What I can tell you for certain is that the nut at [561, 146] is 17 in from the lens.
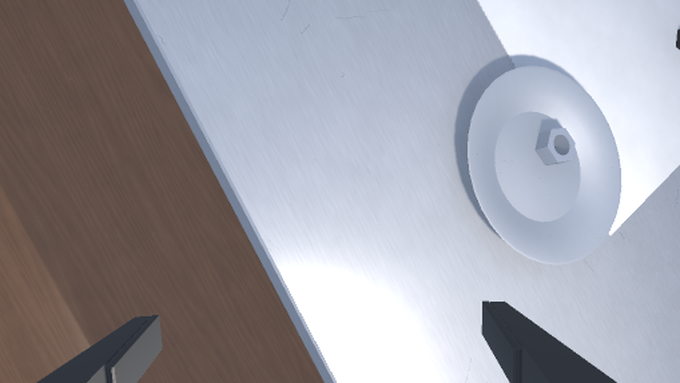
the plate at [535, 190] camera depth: 17 in
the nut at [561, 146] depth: 17 in
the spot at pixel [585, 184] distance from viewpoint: 17 in
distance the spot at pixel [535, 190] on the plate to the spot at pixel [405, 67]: 5 in
